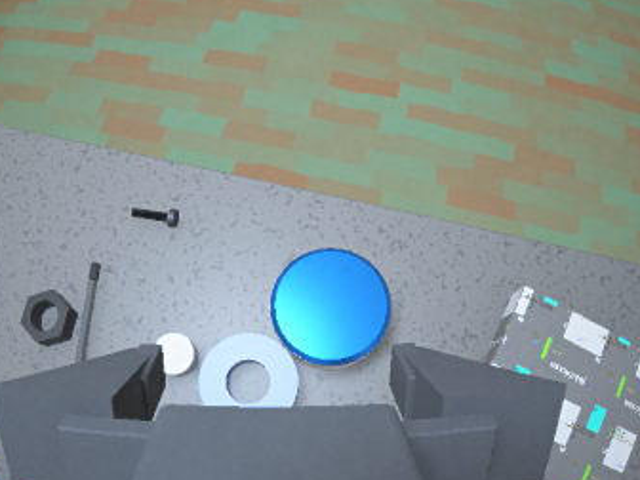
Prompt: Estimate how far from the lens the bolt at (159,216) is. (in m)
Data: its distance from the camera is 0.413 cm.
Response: 0.413 cm can't be right. It looks like about 0.413 metres.

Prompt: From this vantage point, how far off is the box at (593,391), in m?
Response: Approximately 0.356 metres

